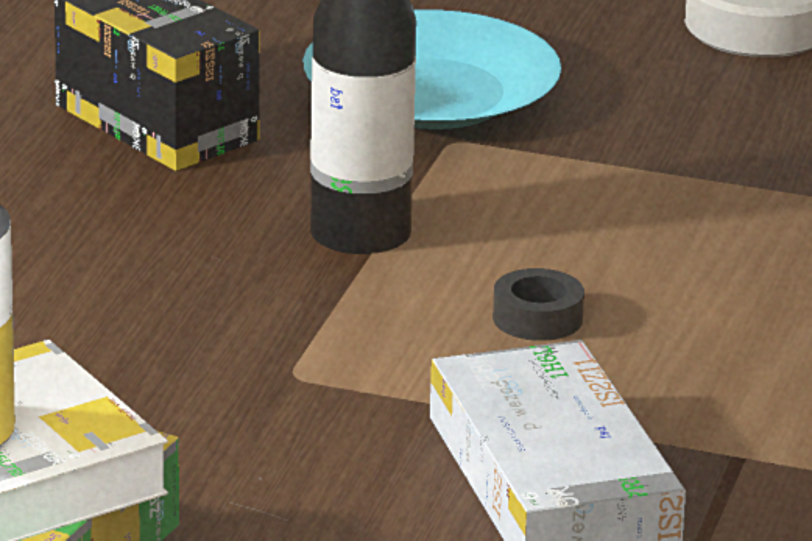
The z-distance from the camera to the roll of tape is 2.37 m.
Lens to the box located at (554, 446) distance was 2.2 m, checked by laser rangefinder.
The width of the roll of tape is 0.05 m.
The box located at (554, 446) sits 2.2 m from the camera.
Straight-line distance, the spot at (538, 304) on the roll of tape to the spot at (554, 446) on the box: 0.19 m.
